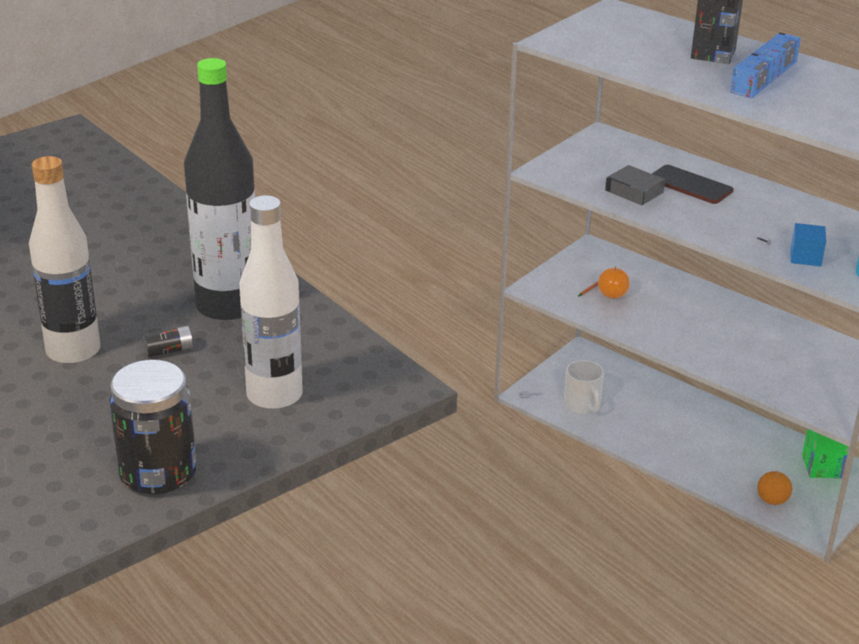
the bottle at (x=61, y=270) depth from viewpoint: 1.5 m
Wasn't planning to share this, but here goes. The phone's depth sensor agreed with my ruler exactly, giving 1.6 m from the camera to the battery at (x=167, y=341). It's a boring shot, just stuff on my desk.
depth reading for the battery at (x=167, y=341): 1.6 m
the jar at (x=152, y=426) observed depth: 1.4 m
